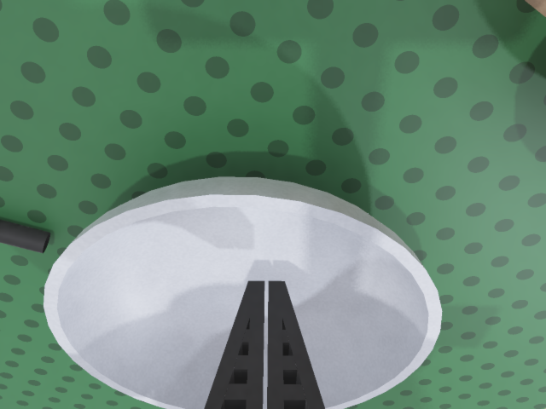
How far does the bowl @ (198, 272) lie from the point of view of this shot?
~13.6 cm
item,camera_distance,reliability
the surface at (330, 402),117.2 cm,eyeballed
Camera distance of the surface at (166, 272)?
~13.6 cm
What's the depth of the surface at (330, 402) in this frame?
~14.6 cm
